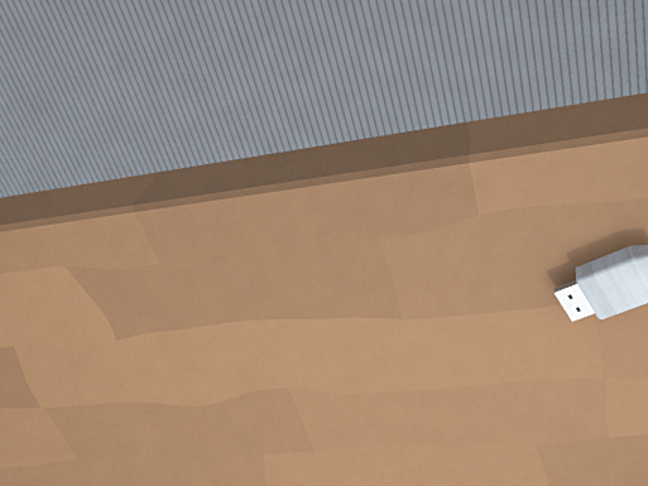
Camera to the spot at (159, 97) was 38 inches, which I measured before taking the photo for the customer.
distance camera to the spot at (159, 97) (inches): 38
